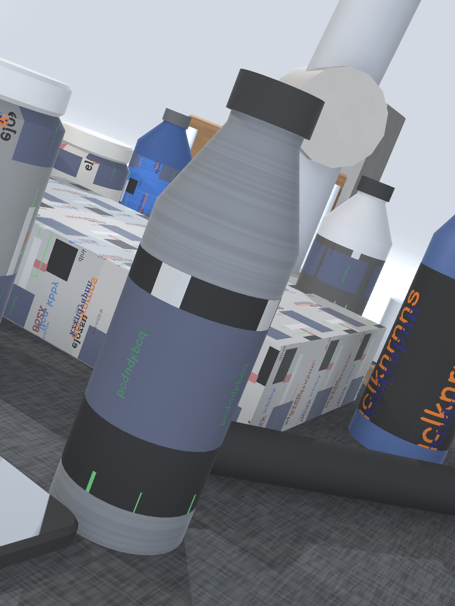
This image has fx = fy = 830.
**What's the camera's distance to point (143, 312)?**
26.8 cm

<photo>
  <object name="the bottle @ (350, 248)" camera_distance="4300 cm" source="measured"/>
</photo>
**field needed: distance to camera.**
About 68.9 cm, going by the photo. Is 4300 cm a typo?

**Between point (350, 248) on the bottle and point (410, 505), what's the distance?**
31.5 cm

